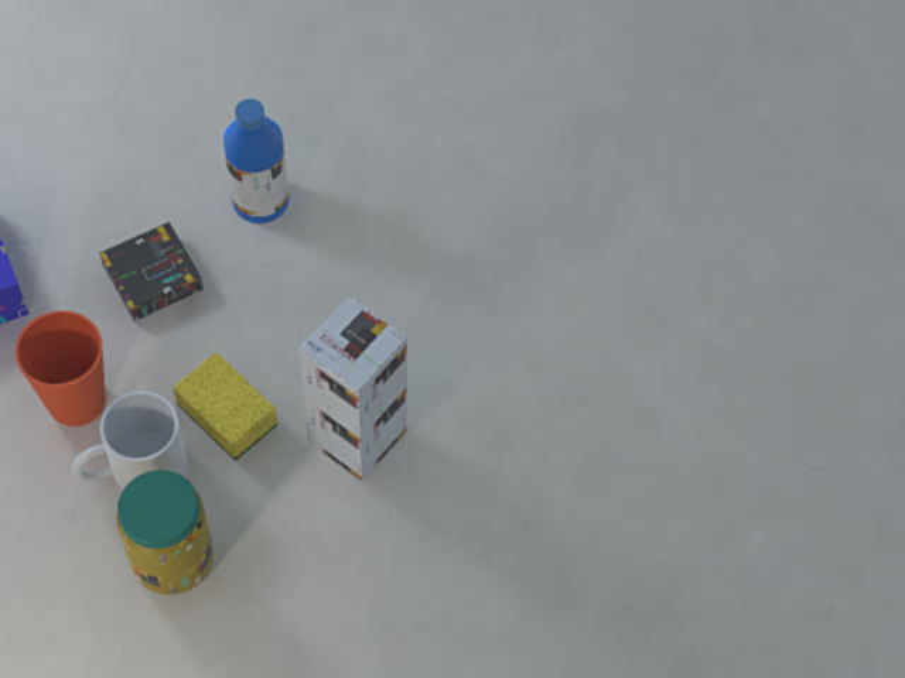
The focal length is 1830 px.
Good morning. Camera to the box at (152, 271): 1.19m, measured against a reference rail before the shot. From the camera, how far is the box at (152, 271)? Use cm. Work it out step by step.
Depth = 119.0 cm, as given
So the depth is 119.0 cm.
